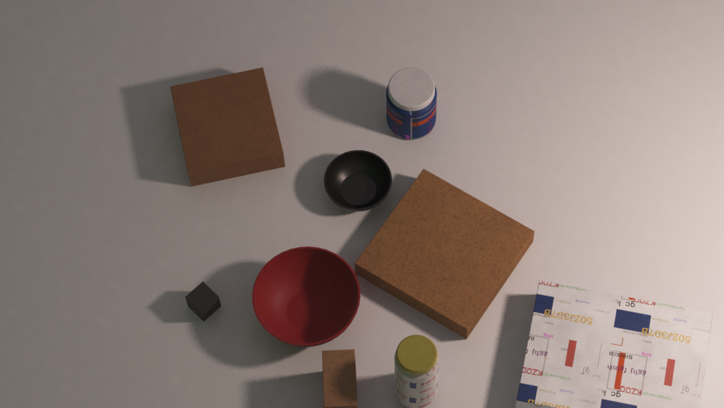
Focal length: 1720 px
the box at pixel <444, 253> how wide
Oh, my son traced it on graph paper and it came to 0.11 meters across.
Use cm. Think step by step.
Physical size ≈ 11.0 cm (from the question)
There's nothing to calculate: the width is 11.0 cm.
